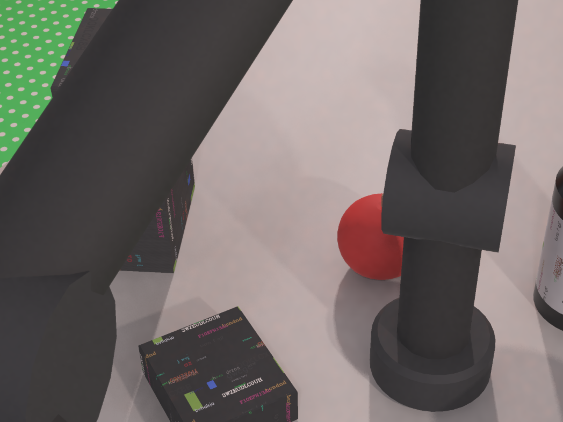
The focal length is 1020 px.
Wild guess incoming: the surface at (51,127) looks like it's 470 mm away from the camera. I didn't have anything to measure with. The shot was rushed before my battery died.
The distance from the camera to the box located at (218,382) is 640 mm.
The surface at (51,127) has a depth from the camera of 304 mm.
